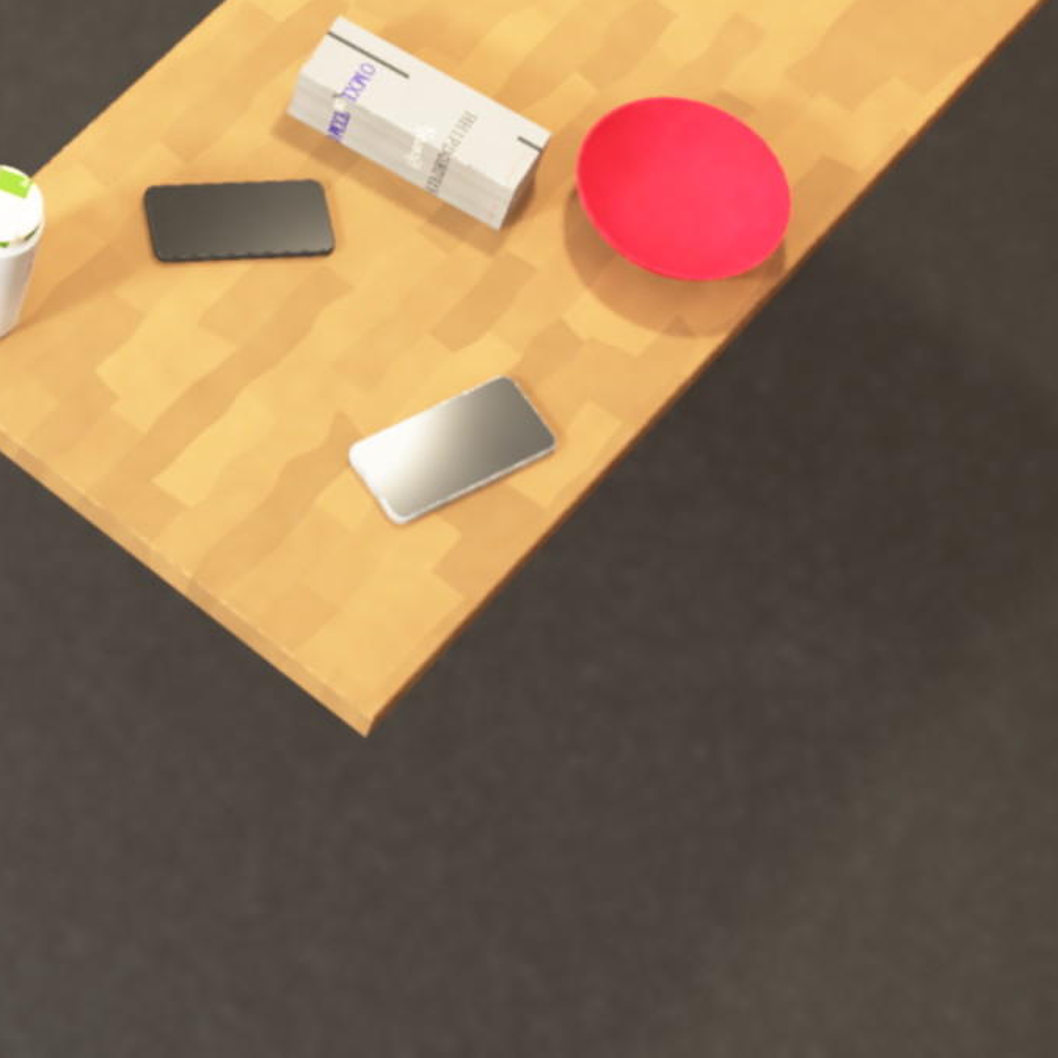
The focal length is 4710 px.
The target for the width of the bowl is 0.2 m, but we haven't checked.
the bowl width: 0.18 m
